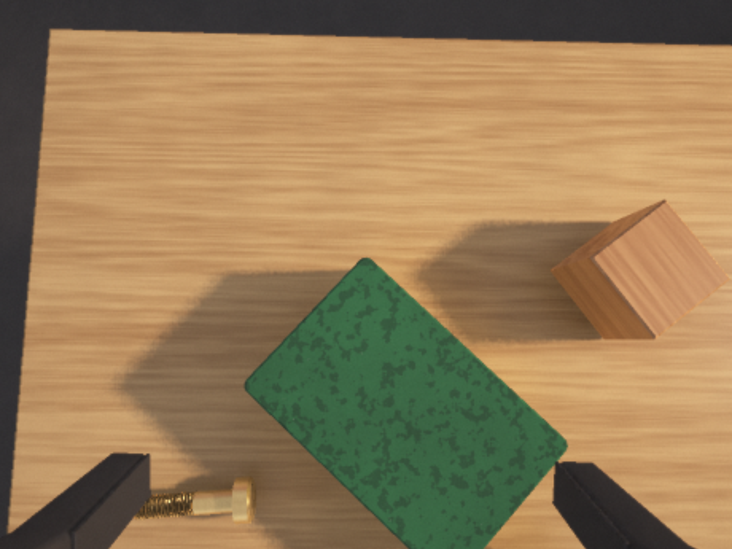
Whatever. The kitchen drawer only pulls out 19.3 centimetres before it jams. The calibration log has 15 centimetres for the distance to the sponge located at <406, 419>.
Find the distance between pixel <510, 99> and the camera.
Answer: roughly 19.5 centimetres
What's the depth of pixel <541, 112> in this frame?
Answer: roughly 19.5 centimetres
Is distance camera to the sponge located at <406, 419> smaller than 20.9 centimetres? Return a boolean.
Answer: true
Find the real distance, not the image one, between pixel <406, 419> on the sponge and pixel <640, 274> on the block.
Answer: roughly 8.4 centimetres
